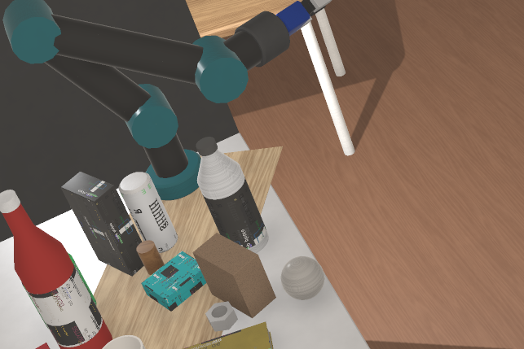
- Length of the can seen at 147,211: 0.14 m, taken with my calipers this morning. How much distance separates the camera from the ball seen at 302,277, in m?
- The depth of the ball seen at 302,277 is 1.78 meters.
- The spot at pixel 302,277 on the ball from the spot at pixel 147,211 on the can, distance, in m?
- The 3D distance between the spot at pixel 302,277 on the ball and the spot at pixel 147,211 on the can comes to 0.31 meters.
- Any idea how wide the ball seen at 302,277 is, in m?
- The ball seen at 302,277 measures 0.06 meters across.
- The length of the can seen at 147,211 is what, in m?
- The overall length of the can seen at 147,211 works out to 0.14 meters.
